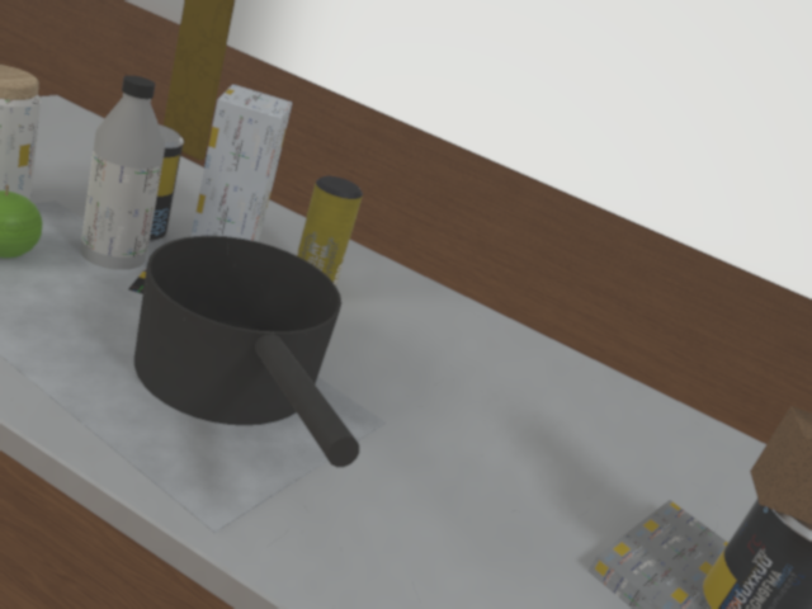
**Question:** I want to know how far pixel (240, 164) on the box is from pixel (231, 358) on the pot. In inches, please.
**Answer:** 11.2

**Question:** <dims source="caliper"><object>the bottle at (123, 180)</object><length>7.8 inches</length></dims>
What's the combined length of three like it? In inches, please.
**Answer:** 23.4

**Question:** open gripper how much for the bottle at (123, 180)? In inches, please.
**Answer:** 2.5

